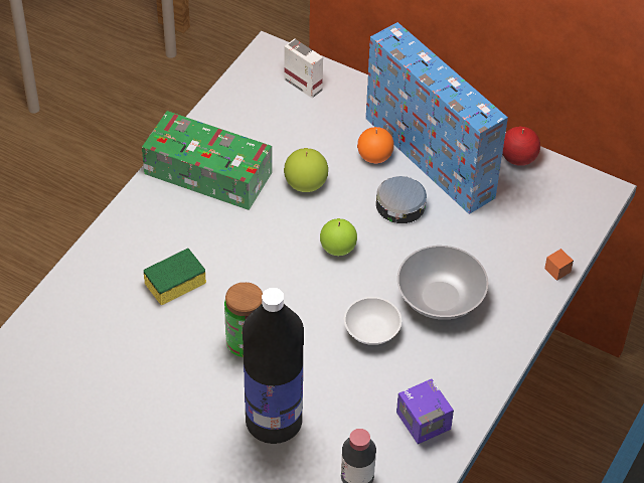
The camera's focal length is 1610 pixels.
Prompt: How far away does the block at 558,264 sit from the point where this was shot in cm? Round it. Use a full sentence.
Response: Relative to the camera, the block at 558,264 sits at a depth of 265 cm.

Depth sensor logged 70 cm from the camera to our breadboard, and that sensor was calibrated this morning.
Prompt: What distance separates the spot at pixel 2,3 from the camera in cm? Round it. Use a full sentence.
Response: The spot at pixel 2,3 sits 419 cm from the camera.

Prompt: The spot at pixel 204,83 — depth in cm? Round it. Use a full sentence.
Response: Measured from the camera, the spot at pixel 204,83 is 402 cm away.

